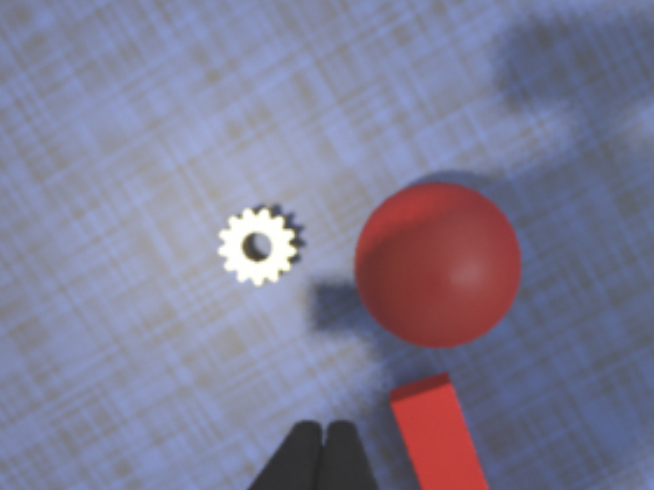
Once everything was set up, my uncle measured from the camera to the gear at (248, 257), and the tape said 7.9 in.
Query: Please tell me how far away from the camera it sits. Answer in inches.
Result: 7.9
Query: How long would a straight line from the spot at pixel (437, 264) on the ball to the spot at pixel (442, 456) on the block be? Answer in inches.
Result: 3.2
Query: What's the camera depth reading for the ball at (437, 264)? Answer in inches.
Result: 6
